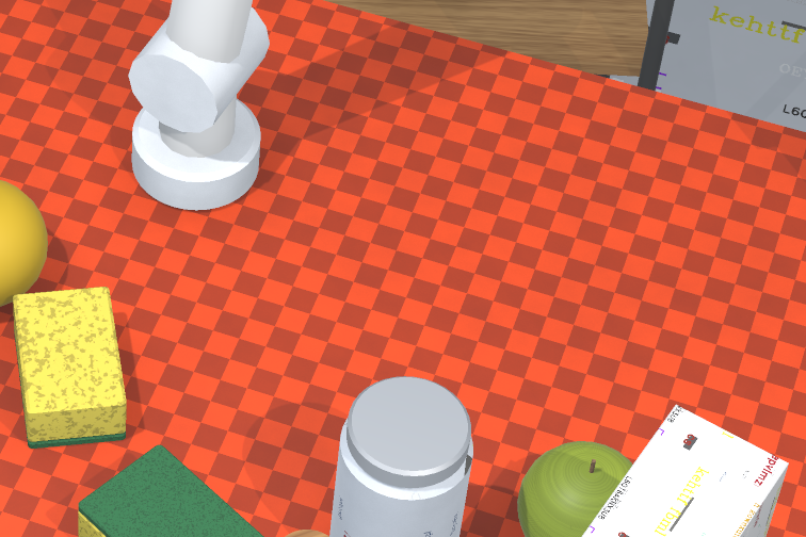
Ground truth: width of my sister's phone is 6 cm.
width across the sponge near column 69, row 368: 6 cm
